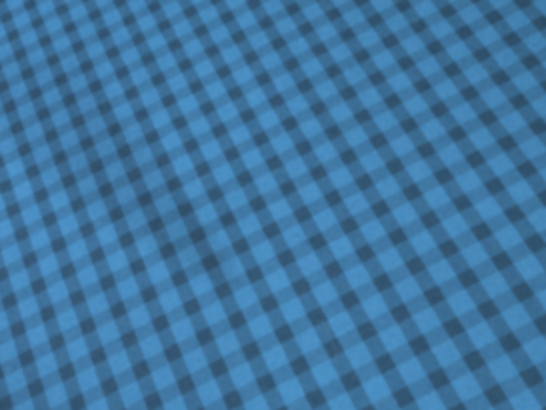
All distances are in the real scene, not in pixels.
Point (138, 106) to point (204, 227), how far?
Around 77 mm, point to point.

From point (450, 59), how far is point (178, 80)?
That's roughly 128 mm.

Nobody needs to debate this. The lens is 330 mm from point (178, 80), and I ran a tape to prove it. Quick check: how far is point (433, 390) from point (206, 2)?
Straight line: 213 mm.

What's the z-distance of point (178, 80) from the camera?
You said it's 330 mm.

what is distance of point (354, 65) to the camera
It's 312 mm away.

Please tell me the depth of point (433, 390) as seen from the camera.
239 mm from the camera.

